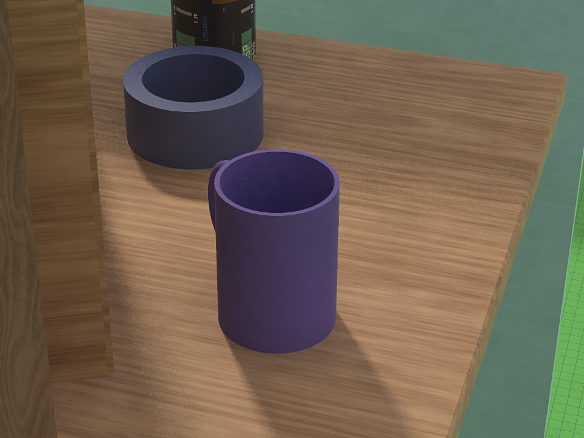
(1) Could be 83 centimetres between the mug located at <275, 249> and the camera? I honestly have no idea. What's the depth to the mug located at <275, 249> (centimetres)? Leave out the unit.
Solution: 82.1
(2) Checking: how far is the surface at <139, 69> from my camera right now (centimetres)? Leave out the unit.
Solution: 106.6
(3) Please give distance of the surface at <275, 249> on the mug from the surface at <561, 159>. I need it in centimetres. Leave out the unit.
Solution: 64.8
